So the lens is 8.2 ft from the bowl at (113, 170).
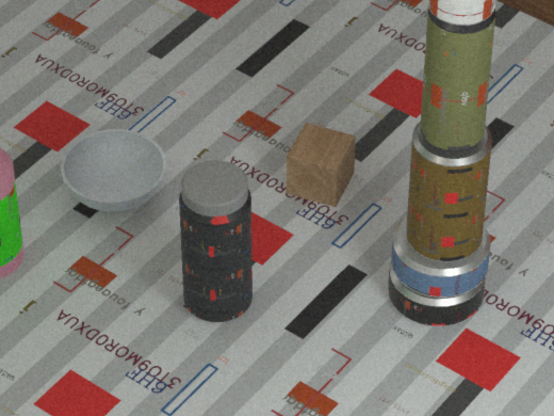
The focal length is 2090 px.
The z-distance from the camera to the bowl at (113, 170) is 8.2 ft.
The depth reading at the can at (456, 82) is 6.9 ft.
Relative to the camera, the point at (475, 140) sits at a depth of 7.1 ft.
